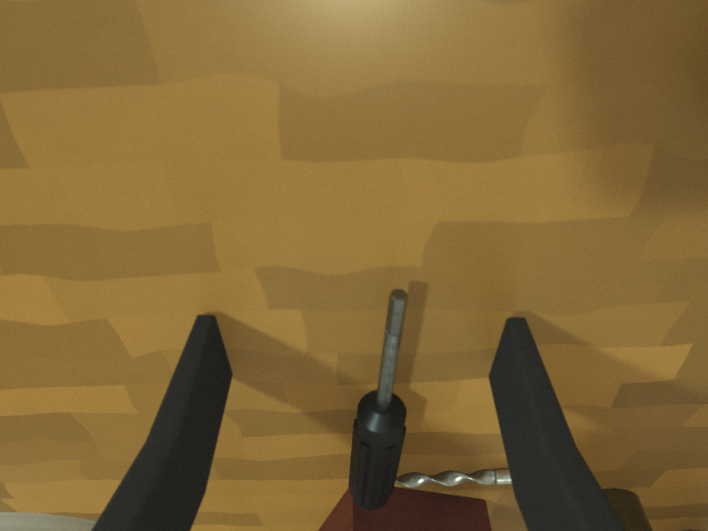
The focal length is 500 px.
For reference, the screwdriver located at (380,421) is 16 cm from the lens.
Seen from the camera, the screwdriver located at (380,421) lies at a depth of 16 cm.
